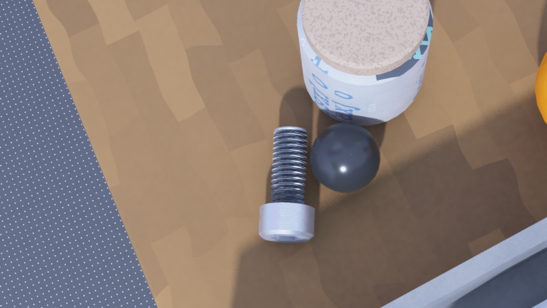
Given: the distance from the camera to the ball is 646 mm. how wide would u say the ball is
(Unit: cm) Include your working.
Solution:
Distance ≈ 64.6 cm (from the question)
Edges: (310, 157), (380, 157)
Apparent size = 380 - 310 = 70 px
Focal length ≈ 1160 px
Physical size = distance × apparent size / focal length = 64.6 × 70 / 1160 = 3.9 cm
